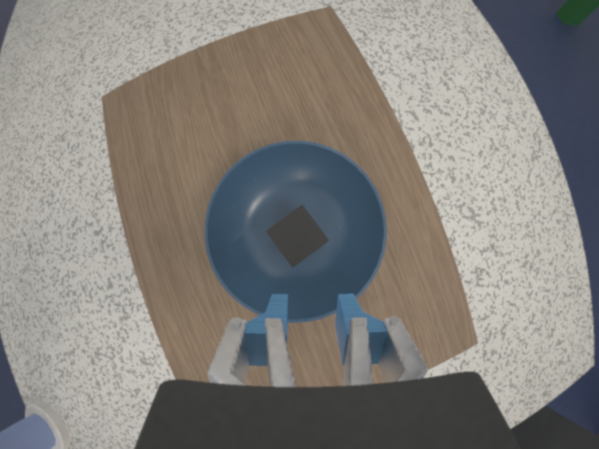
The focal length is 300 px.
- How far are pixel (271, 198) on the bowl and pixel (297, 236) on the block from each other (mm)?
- I'd say 62 mm.
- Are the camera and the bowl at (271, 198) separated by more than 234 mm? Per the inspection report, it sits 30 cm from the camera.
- Yep
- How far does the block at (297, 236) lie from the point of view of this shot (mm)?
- The depth is 257 mm.
